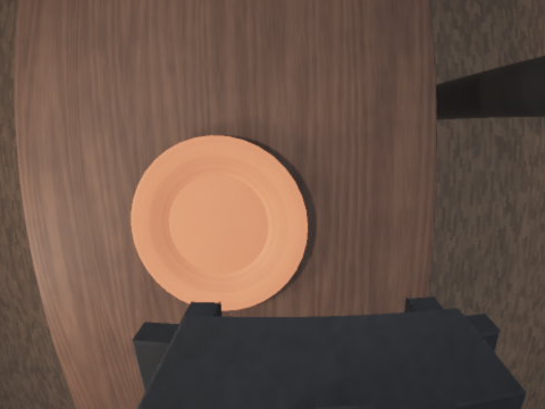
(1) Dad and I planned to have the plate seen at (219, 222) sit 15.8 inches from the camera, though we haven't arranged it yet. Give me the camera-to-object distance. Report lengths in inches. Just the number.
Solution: 17.4
